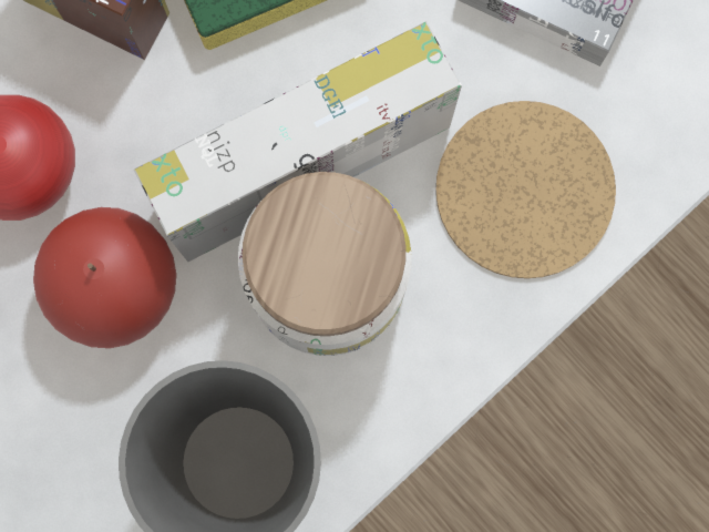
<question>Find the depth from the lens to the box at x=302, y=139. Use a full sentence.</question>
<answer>The depth at the box at x=302, y=139 is 675 millimeters.</answer>
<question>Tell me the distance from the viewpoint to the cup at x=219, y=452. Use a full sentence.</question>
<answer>The cup at x=219, y=452 is at a depth of 737 millimeters.</answer>
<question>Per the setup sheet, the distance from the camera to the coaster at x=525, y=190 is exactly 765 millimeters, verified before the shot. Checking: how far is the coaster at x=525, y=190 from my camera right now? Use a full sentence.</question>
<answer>The camera is separated from the coaster at x=525, y=190 by 765 millimeters.</answer>
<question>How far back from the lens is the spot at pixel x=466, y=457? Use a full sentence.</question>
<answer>The camera is separated from the spot at pixel x=466, y=457 by 1421 millimeters.</answer>
